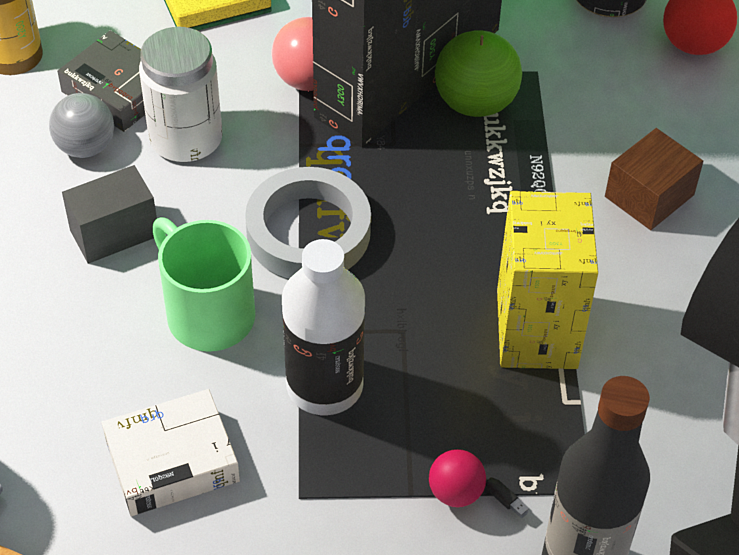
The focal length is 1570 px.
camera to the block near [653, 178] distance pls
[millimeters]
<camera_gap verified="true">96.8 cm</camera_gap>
968 millimeters

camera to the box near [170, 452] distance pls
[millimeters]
roughly 858 millimeters

